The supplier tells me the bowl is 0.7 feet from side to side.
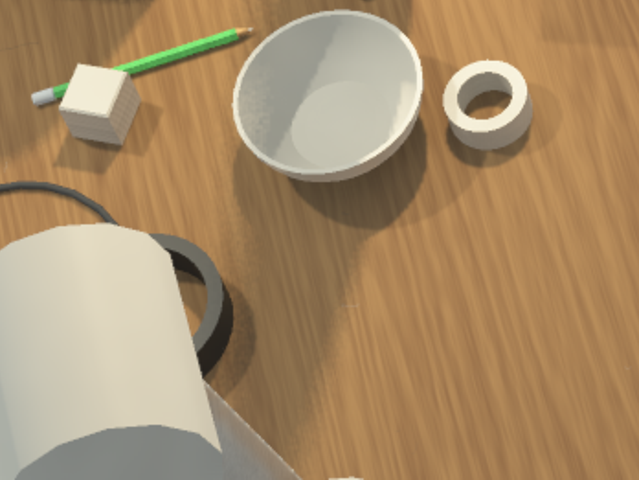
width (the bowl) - 0.7 feet.
